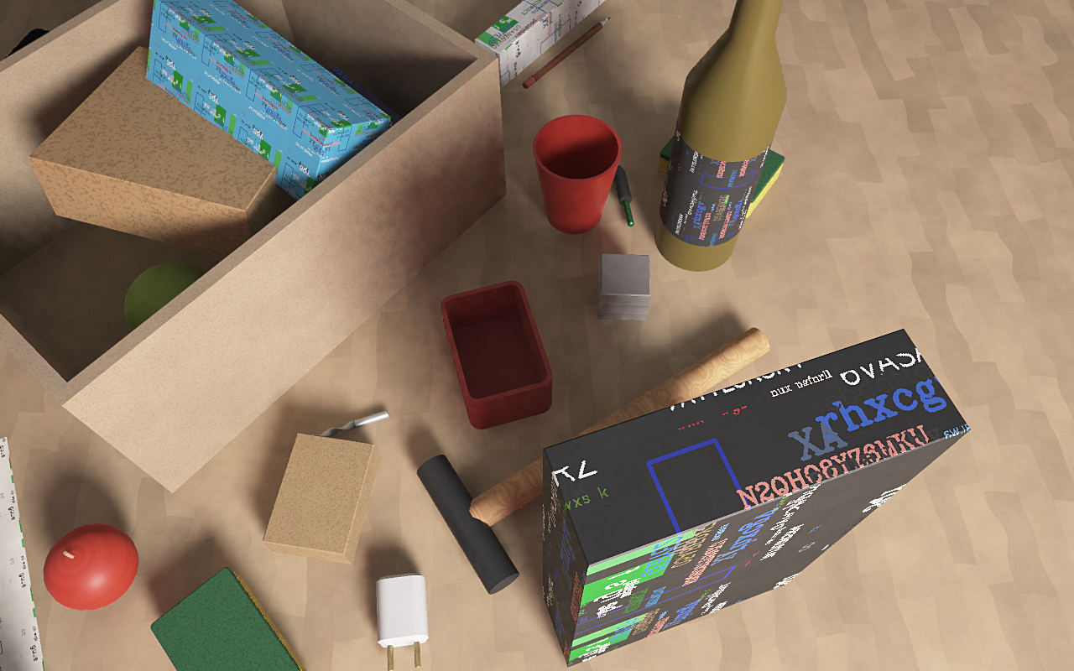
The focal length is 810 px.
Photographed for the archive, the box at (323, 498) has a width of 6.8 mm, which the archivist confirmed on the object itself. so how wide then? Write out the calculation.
6.8 mm can't be right, so I'll go by the picture.
Distance from the camera ≈ 61.5 cm
Edges: (280, 486), (366, 509)
Size in pixels = sqrt((366 - 280)^2 + (509 - 486)^2) = 89 px
Real size = distance from the camera * size in pixels / focal length = 61.5 * 89 / 810 = 6.8 cm
